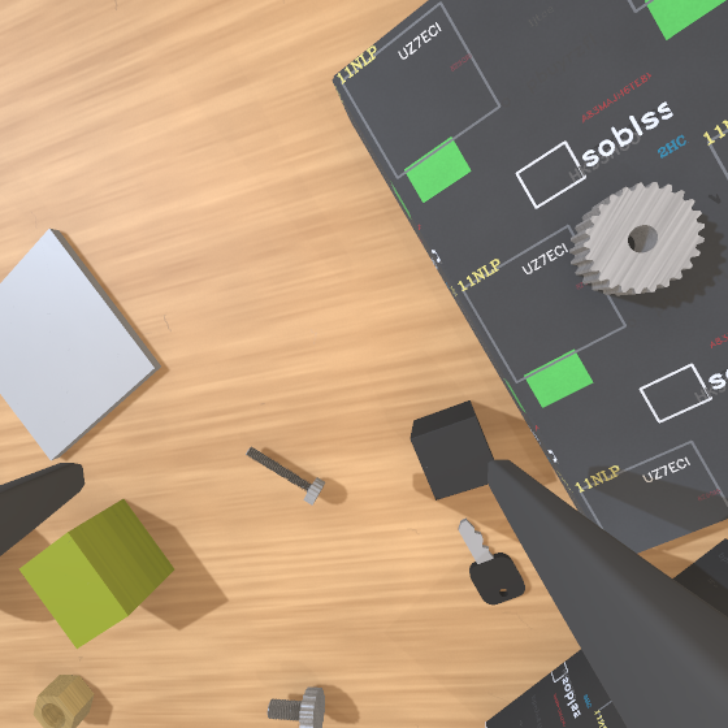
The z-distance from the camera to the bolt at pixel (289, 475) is 182 millimetres.
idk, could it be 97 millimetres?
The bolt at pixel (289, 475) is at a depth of 182 millimetres.
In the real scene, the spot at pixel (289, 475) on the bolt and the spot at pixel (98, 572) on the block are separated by 99 millimetres, point to point.
